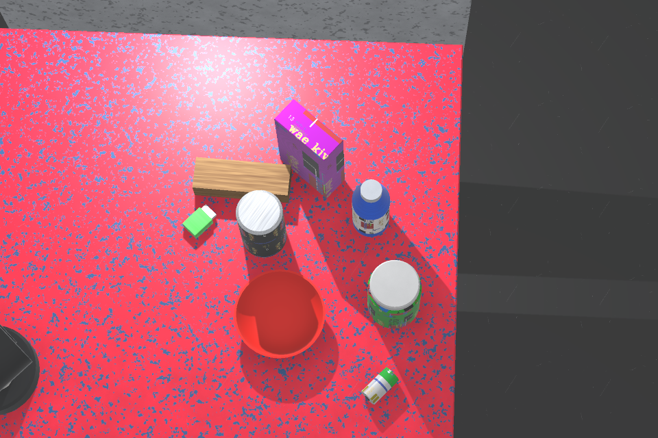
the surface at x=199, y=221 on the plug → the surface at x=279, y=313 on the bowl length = 18 cm
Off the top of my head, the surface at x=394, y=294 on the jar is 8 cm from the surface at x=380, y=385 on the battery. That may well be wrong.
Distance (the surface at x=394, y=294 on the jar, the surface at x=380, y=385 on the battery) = 14 cm
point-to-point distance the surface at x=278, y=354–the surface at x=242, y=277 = 14 cm
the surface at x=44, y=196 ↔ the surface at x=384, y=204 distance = 52 cm
